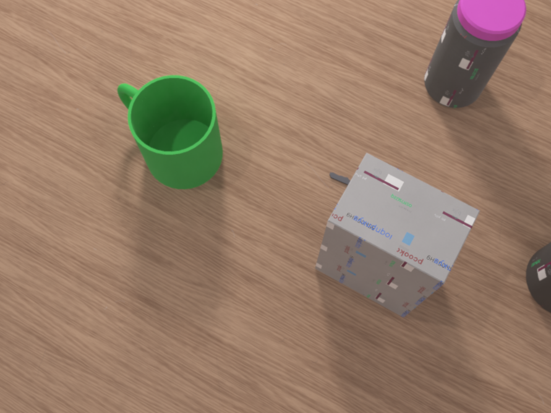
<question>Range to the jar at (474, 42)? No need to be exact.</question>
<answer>I'd say 61cm.</answer>
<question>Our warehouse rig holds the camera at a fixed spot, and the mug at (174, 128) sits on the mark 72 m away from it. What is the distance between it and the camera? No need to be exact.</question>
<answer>It looks closer to 72cm, so I'd double-check that 72 m.</answer>
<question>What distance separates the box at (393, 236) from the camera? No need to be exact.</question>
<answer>About 51cm from the camera.</answer>
